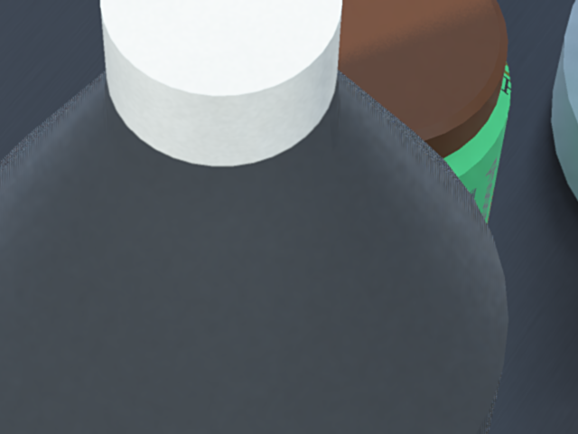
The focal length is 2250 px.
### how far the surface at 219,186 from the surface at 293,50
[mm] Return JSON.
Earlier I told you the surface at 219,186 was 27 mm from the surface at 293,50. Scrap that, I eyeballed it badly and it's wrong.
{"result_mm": 23}

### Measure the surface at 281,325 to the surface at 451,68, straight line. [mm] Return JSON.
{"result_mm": 210}

